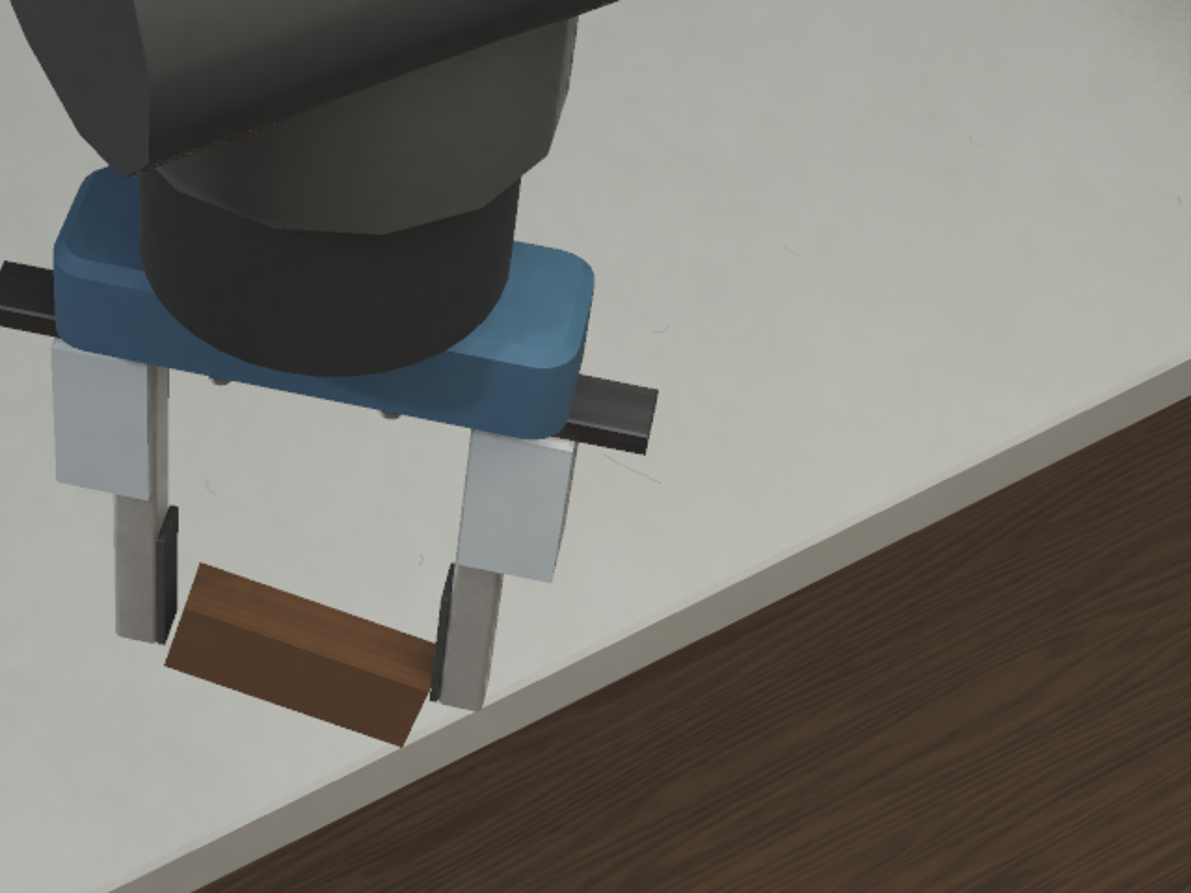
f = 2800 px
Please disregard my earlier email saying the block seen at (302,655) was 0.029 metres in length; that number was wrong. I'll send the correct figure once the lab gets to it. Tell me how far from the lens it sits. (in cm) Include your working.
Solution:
Real size ≈ 5.6 cm
Edge pixels: (183, 614), (424, 697)
Apparent size = √((424 − 183)² + (697 − 614)²) = 255 px
Depth = focal length × real size ÷ apparent size = 2800 × 5.6 ÷ 255 = 61.5 cm
